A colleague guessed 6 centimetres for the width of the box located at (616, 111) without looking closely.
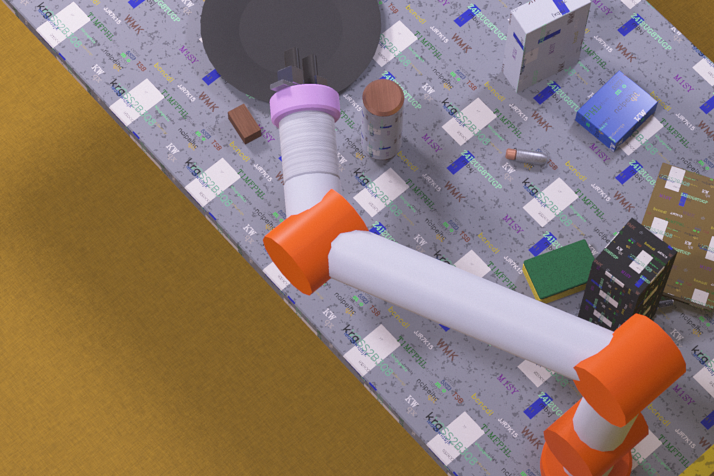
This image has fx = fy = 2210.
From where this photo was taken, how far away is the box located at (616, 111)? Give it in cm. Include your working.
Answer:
Real size: about 9.0 cm
Edge pixels: (592, 134), (640, 87)
Size in pixels = sqrt((640 - 592)^2 + (134 - 87)^2) = 67 px
Distance from the camera = focal length * real size / size in pixels = 2210 * 9.0 / 67 = 296.9 cm
